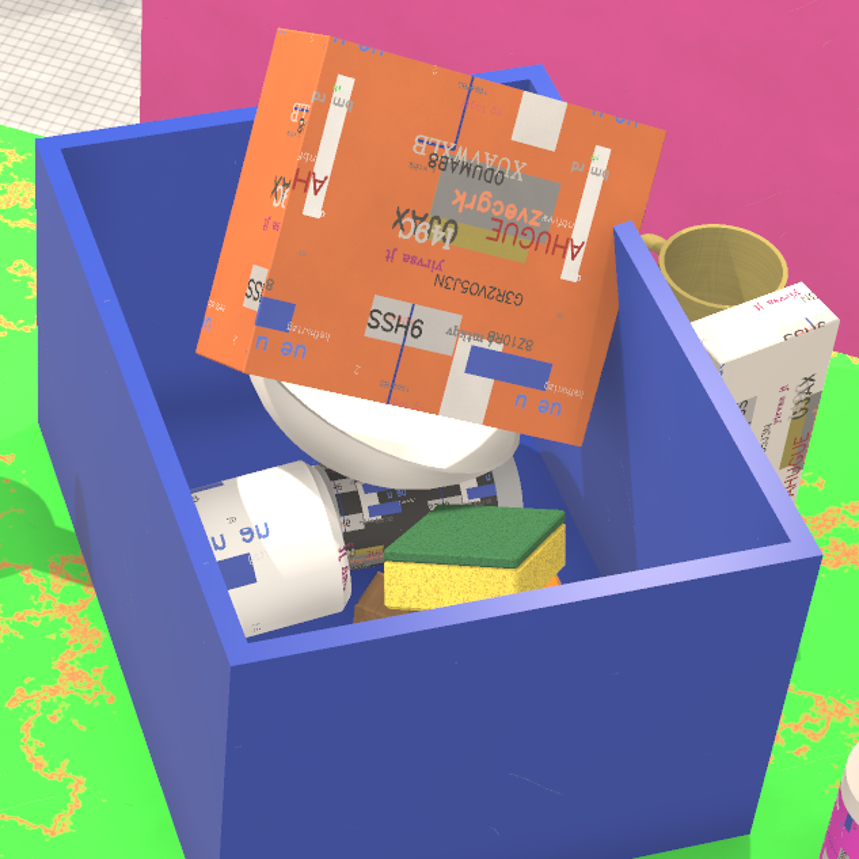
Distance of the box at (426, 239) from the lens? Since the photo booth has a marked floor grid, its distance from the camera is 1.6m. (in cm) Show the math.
Depth = 160.0 cm (your figure)
So the depth is 160.0 cm.
